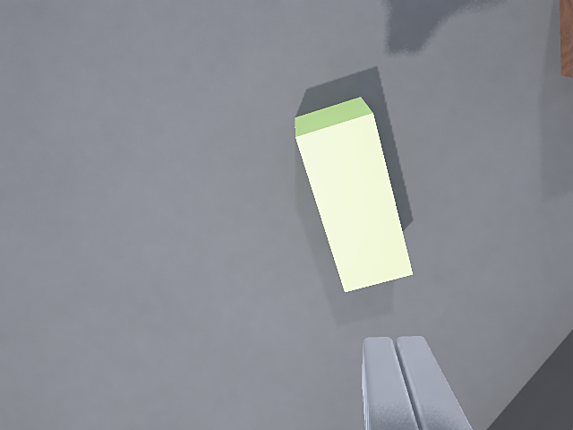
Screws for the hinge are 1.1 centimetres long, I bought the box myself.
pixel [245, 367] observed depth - 28.9 centimetres
